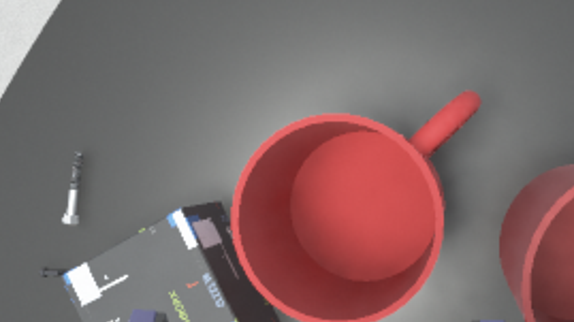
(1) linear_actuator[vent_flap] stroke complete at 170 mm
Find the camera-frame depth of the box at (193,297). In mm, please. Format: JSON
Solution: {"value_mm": 294}
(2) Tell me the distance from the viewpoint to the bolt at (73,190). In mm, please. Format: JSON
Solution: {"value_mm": 365}
